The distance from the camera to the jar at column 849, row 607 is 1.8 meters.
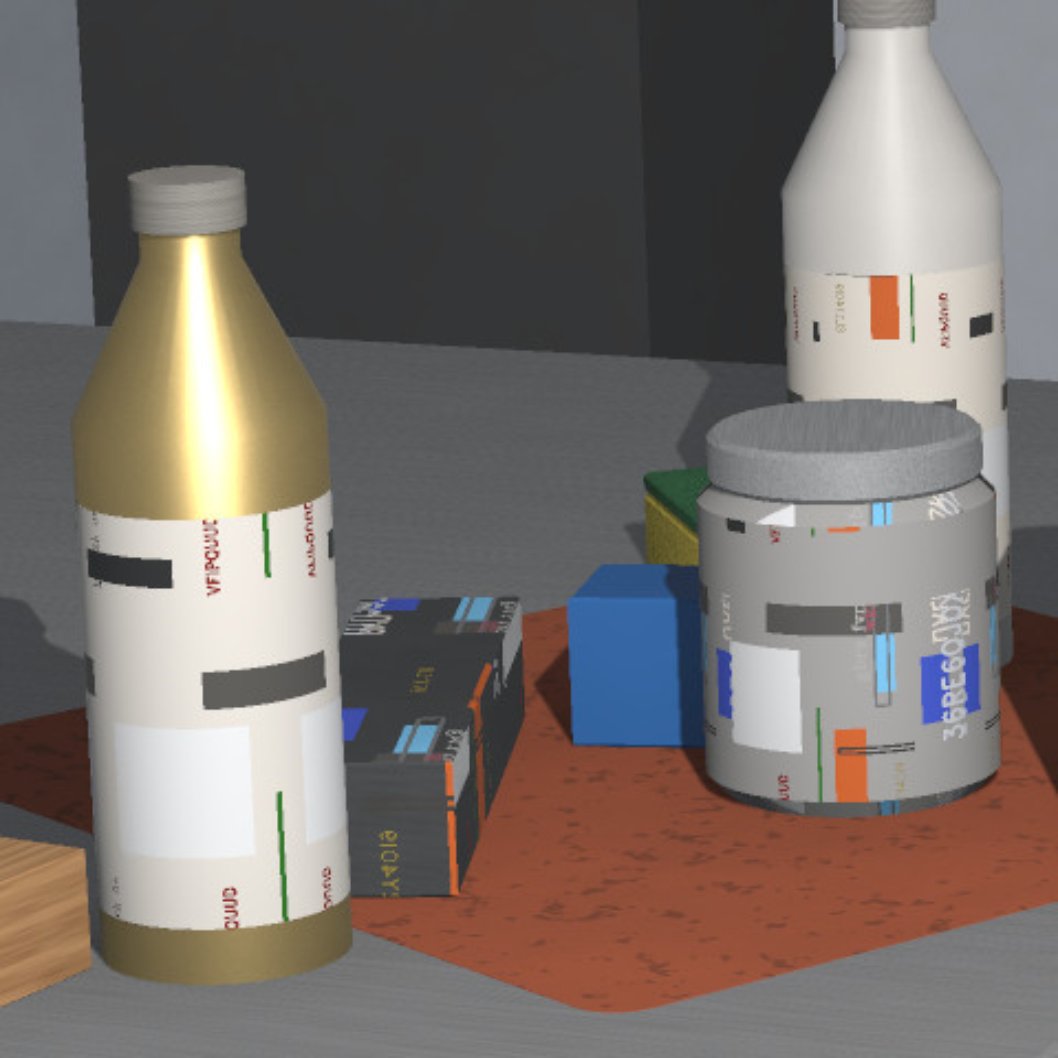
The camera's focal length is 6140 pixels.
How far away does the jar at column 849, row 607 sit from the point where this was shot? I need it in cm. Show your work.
Depth = 180.0 cm (from the question)
So the depth is 180.0 cm.
